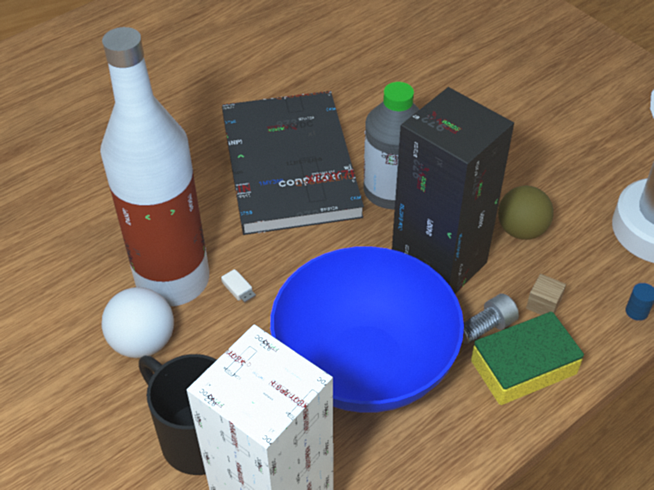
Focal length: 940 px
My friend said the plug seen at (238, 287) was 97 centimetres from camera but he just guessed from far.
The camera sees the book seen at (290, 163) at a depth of 105 centimetres.
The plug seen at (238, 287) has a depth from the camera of 95 centimetres.
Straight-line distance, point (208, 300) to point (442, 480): 30 centimetres.
